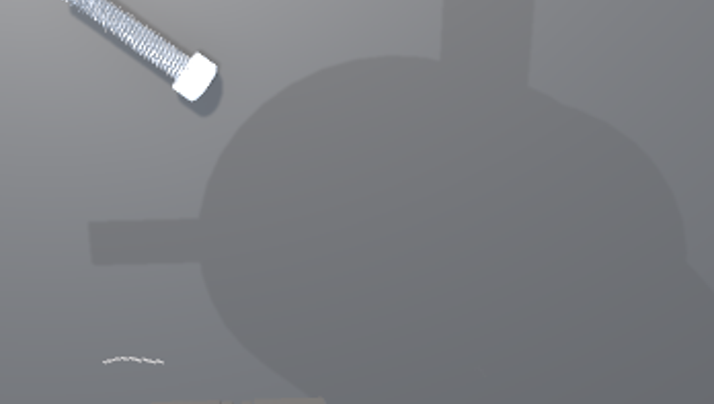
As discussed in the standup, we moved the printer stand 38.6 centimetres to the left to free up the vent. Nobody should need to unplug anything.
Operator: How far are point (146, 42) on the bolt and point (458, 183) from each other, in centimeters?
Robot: 7.8 cm.
